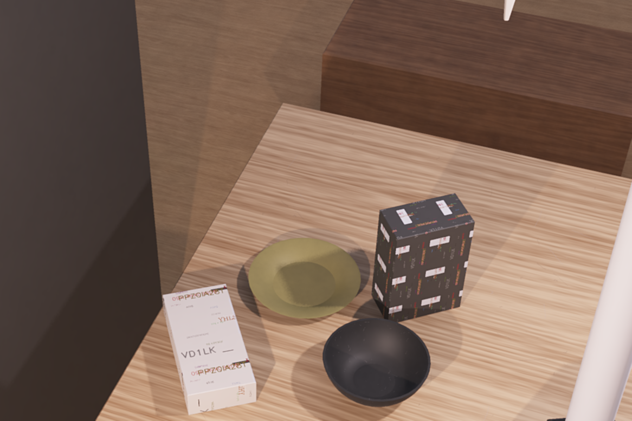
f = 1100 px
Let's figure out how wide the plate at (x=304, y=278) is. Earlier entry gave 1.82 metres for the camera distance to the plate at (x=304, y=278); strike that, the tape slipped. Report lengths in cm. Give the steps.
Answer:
Distance from the camera ≈ 150.4 cm
Edge pixels: (248, 278), (360, 278)
Size in pixels = 360 − 248 = 112 px
Physical size = distance from the camera × size in pixels / focal length = 150.4 × 112 / 1100 = 15.3 cm
